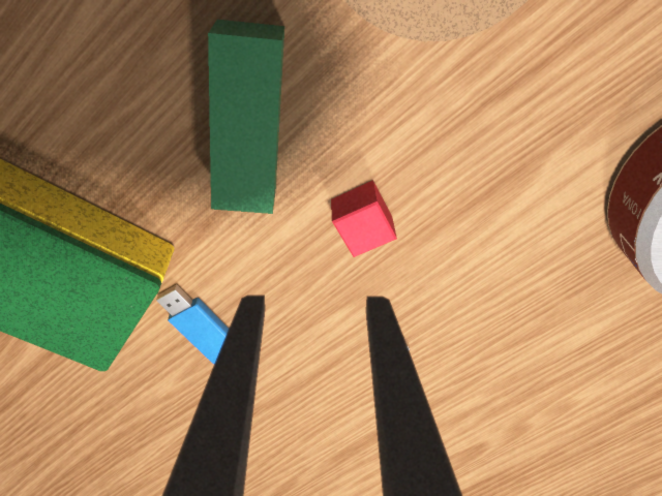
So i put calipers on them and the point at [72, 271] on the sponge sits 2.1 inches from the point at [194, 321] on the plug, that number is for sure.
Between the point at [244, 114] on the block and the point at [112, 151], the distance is 2.1 inches.
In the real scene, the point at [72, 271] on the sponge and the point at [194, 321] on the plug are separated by 2.1 inches, point to point.
